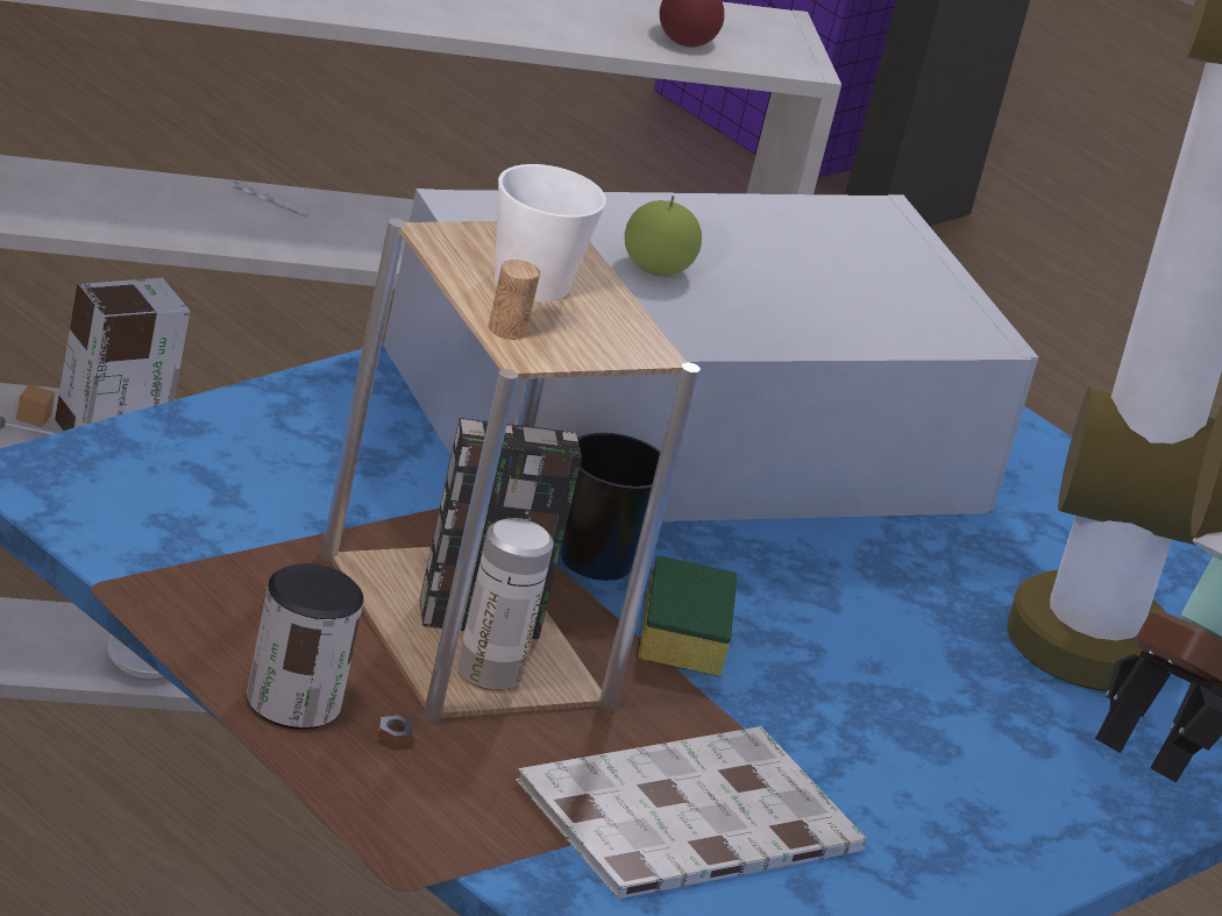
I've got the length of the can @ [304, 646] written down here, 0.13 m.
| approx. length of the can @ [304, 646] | 0.13 m |
